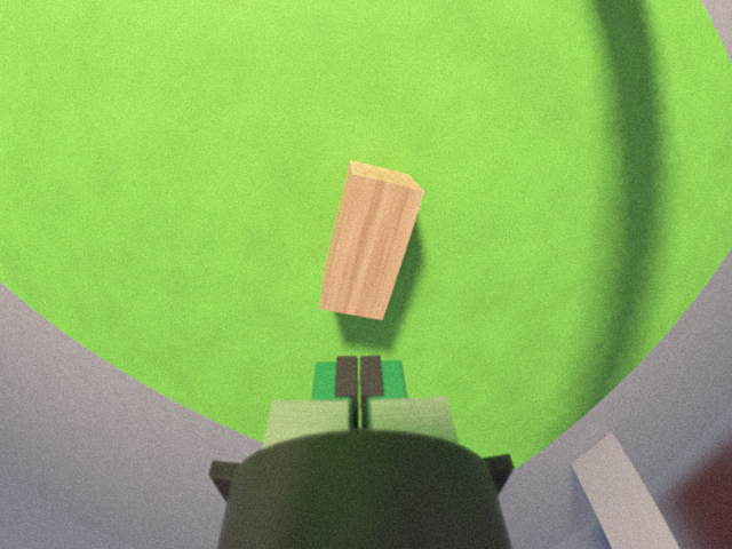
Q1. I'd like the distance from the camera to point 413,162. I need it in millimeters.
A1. ~260 mm

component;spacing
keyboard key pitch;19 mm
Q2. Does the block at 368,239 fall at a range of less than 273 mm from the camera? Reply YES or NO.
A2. YES

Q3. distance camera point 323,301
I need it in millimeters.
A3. ~249 mm

